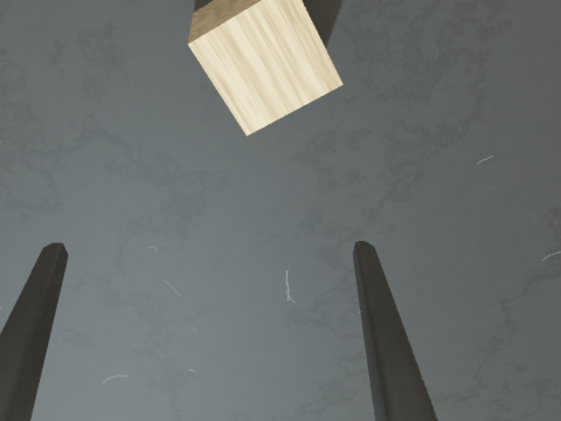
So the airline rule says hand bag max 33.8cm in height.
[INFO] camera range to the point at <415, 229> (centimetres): 25.3
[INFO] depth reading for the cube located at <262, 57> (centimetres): 16.5
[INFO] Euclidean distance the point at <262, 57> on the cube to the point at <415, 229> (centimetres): 12.4
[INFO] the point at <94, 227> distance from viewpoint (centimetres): 23.7
